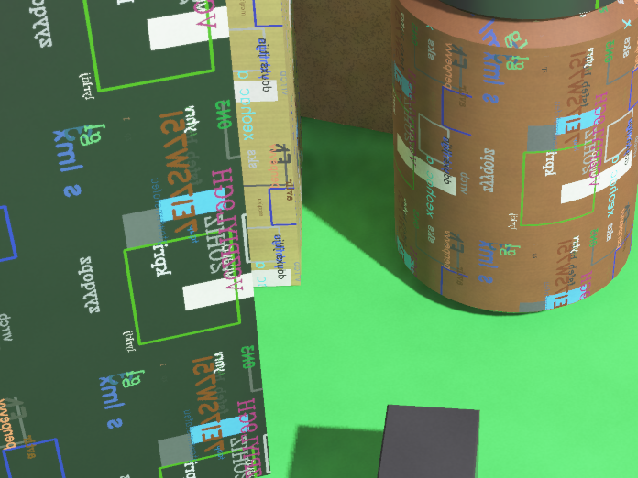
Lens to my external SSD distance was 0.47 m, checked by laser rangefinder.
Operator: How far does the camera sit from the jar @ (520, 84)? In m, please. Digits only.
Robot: 0.435
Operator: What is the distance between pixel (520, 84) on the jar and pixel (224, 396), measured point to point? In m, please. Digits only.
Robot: 0.113
